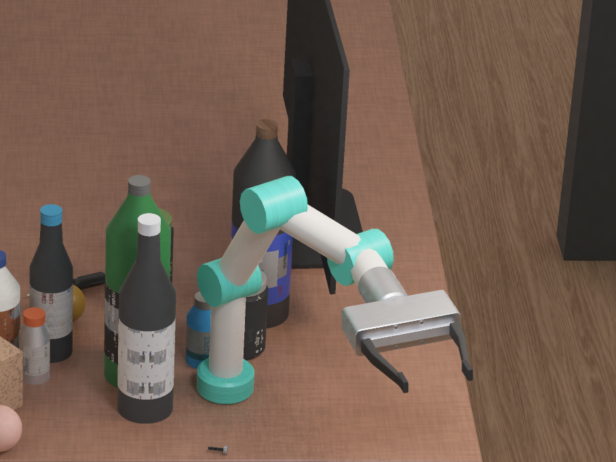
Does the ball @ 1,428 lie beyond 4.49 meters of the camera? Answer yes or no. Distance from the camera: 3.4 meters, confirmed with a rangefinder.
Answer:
no
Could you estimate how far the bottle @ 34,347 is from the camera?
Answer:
roughly 3.53 meters
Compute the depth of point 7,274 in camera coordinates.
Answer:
roughly 3.53 meters
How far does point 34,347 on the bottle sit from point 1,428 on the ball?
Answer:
roughly 0.16 meters
